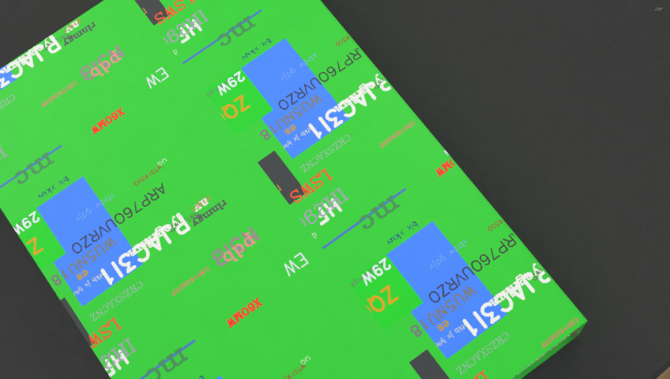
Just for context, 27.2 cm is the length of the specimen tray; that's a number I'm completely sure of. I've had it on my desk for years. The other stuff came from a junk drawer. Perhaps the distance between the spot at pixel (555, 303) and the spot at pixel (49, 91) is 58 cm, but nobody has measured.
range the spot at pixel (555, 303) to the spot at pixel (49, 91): 22.1 cm
